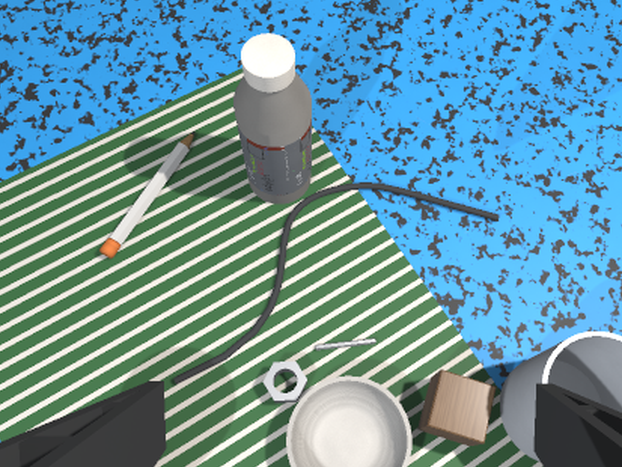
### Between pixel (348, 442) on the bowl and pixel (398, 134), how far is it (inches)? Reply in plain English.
approx 9.6 in

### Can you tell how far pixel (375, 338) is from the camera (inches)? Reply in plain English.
Pixel (375, 338) sits about 16.2 in away.

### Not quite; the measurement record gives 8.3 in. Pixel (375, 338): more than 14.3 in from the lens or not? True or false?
False.

